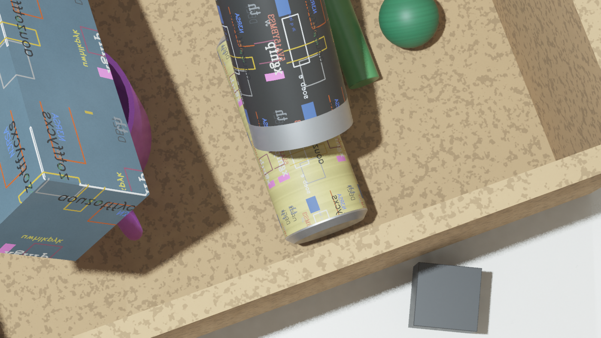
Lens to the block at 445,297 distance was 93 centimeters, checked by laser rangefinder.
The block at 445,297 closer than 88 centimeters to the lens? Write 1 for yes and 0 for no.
0
